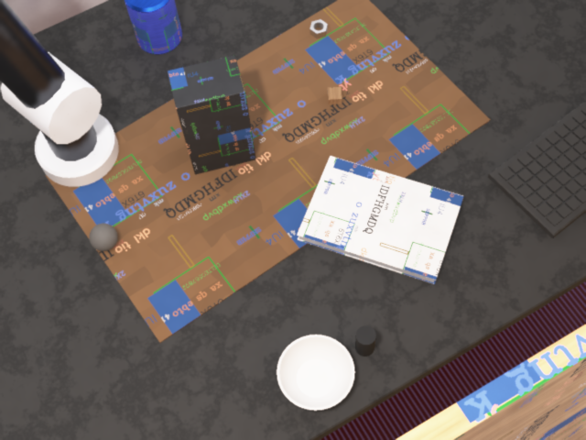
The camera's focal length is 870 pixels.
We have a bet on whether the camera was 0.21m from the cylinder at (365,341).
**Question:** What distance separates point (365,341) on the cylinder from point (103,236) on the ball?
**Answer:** 0.393m

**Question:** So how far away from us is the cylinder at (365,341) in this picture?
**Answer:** 1.12m

